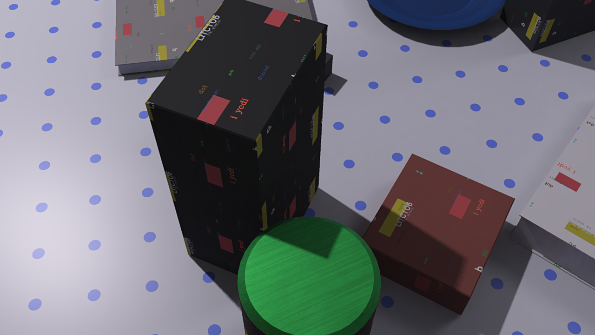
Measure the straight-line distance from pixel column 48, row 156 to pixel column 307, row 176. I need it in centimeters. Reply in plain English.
In the real scene, pixel column 48, row 156 and pixel column 307, row 176 are separated by 21.6 cm, point to point.
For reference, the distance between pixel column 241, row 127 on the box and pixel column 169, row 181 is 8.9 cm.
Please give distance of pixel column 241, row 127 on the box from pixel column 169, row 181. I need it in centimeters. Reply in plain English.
The straight-line distance between pixel column 241, row 127 on the box and pixel column 169, row 181 is 8.9 cm.
